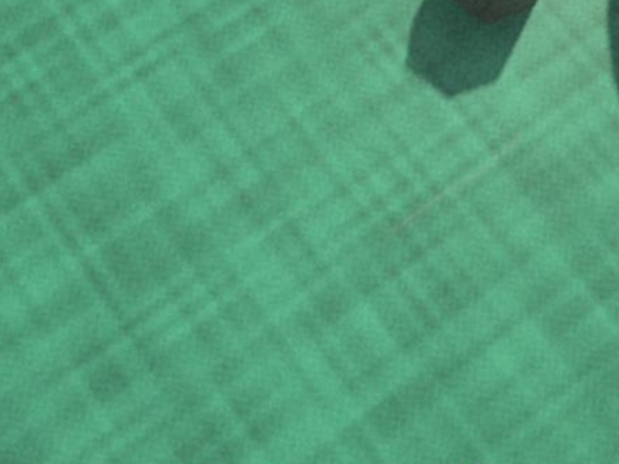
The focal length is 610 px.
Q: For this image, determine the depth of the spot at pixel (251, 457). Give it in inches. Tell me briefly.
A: The spot at pixel (251, 457) sits about 5.8 inches away.
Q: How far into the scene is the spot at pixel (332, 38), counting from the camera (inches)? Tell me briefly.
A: Maybe 6.8 inches.
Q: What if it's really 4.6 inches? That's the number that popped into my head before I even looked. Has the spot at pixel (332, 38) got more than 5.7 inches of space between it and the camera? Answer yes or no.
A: yes
